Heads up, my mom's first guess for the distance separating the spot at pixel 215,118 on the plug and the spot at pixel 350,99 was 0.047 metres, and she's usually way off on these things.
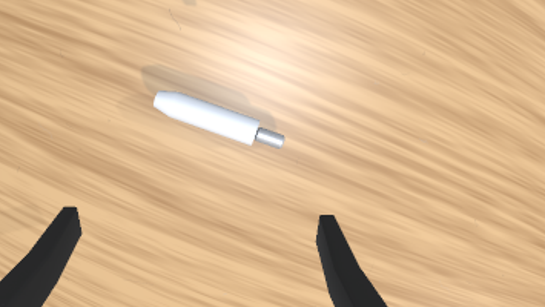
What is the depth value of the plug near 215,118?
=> 0.151 metres
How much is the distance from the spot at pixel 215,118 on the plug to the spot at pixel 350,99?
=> 0.052 metres
